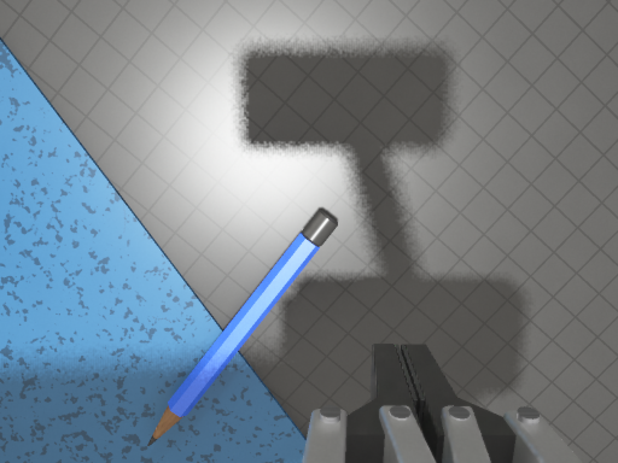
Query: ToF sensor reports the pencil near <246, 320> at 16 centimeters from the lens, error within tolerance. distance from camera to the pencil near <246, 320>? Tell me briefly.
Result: From what you told me, 16 centimeters.
